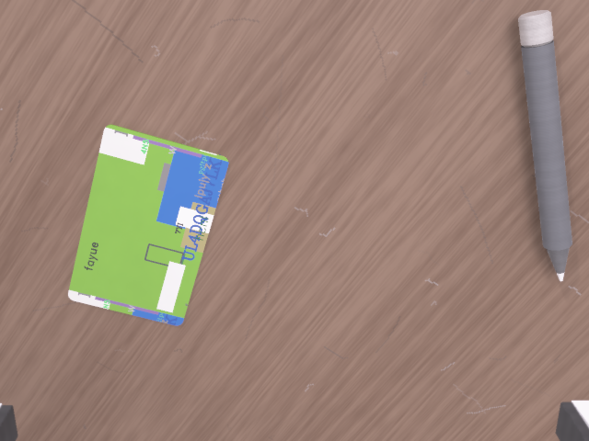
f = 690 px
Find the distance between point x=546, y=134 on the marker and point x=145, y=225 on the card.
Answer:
Just about 17.5 cm.
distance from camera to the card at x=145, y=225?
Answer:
The card at x=145, y=225 sits about 30.5 cm away.
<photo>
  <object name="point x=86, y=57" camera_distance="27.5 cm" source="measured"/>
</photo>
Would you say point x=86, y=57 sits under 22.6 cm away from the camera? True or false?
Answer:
False.
